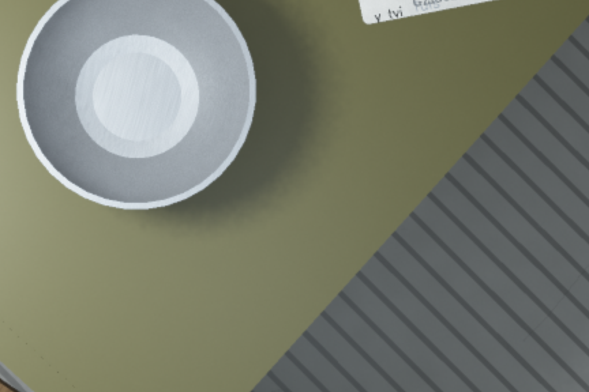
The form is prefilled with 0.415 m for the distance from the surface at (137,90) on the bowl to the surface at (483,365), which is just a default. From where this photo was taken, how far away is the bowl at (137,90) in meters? 1.196 m.
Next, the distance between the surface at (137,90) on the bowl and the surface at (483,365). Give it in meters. 0.359 m.
